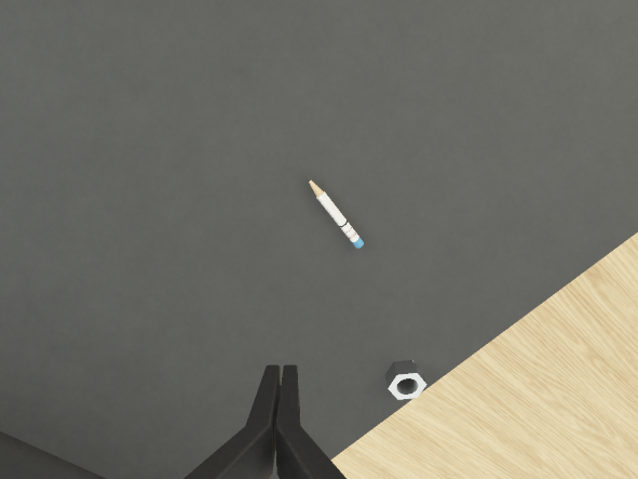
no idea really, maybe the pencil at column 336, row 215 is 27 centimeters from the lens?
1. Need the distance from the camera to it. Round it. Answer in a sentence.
Measured from the camera, the pencil at column 336, row 215 is 35 centimeters away.
